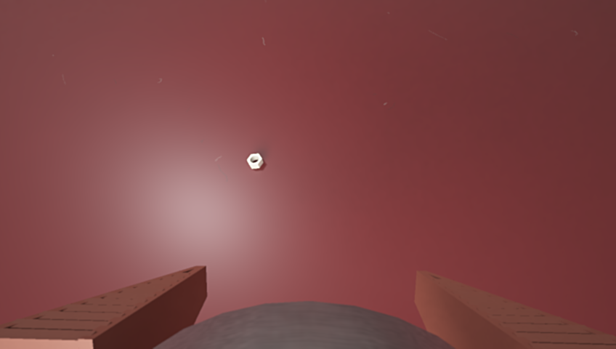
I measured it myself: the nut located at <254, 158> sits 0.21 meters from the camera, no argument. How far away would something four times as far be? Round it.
0.84 meters

